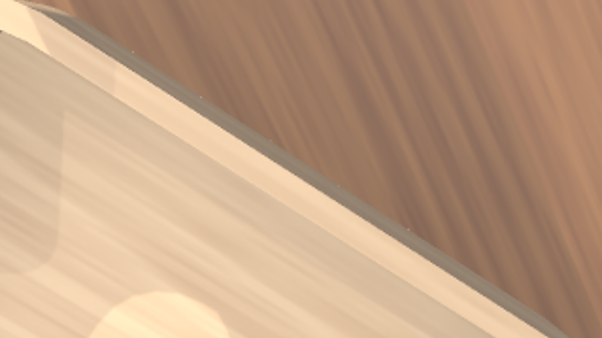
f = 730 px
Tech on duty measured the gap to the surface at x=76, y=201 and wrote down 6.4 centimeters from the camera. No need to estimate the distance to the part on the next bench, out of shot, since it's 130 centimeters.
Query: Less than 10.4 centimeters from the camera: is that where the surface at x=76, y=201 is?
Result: yes
